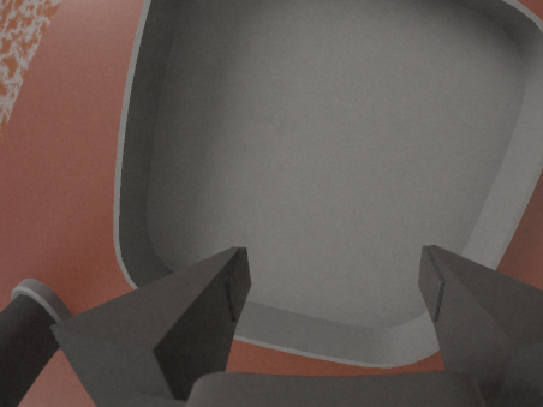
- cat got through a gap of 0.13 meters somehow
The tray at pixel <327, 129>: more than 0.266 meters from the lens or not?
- no
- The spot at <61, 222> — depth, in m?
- 0.28 meters
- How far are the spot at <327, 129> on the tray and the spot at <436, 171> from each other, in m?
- 0.08 meters
